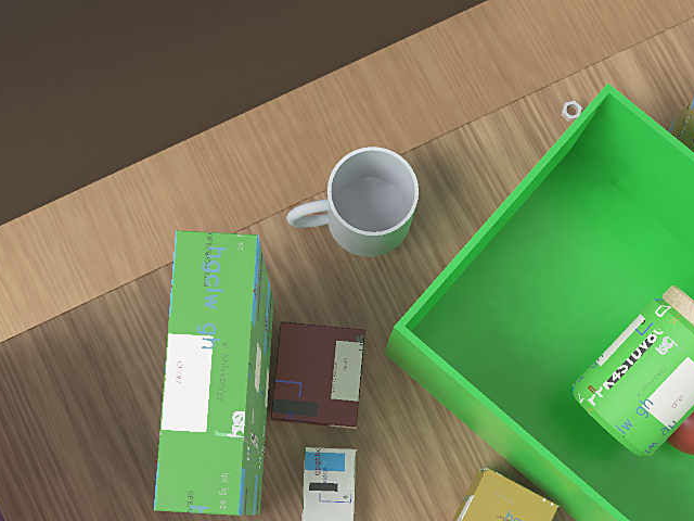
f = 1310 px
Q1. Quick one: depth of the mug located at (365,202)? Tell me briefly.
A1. About 119.3 cm.

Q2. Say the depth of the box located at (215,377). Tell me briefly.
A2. 87.6 cm.

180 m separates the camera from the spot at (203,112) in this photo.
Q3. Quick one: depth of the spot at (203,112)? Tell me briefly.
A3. It looks closer to 180.3 cm, so I'd double-check that 180 m.

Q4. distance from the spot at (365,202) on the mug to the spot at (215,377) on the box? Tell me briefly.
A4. About 36 cm, straight-line.

